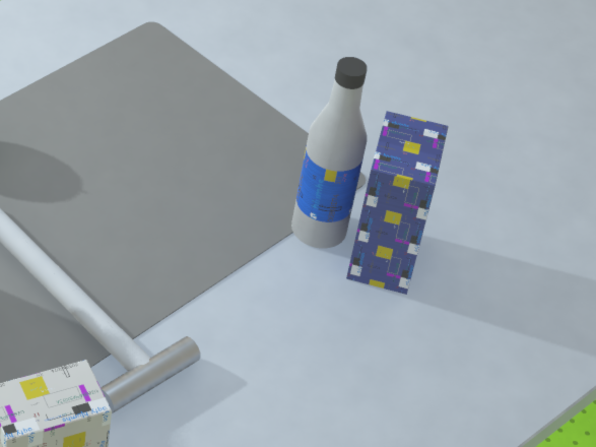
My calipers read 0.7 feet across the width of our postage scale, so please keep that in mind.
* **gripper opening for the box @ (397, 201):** 0.2 feet.
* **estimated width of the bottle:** 0.2 feet.
